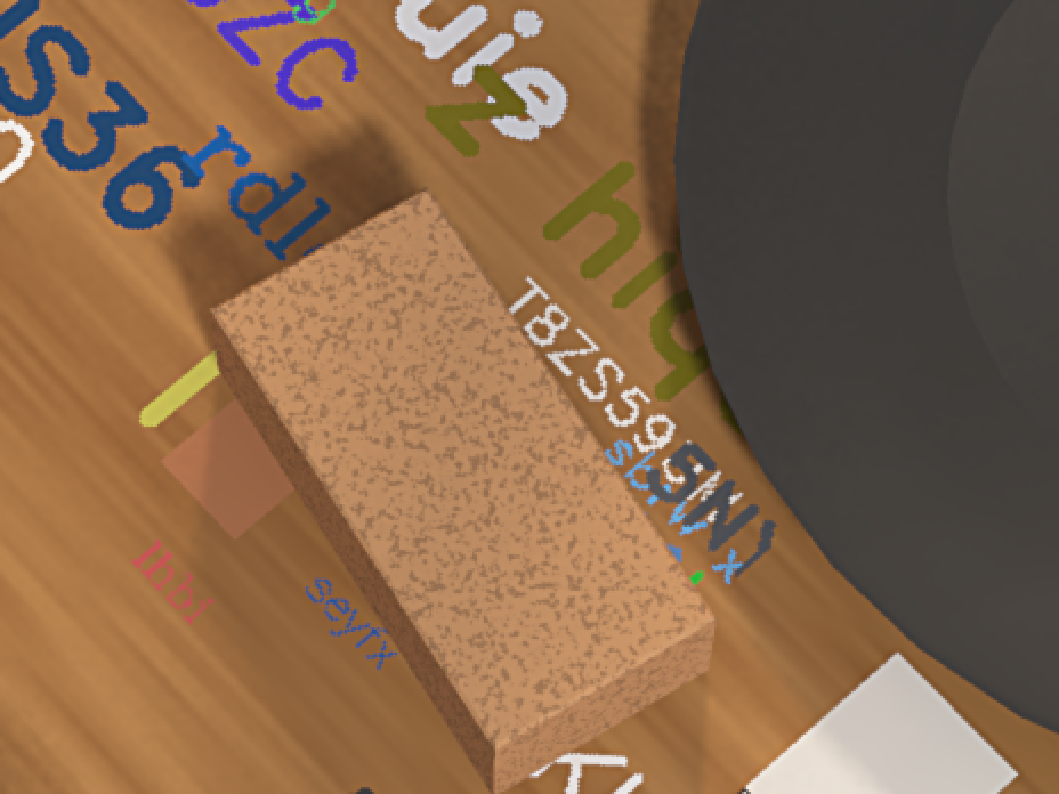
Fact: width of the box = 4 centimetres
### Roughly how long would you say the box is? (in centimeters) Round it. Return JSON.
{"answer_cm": 8}

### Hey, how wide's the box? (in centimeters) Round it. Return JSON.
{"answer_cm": 4}

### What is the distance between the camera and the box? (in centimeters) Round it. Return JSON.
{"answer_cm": 67}

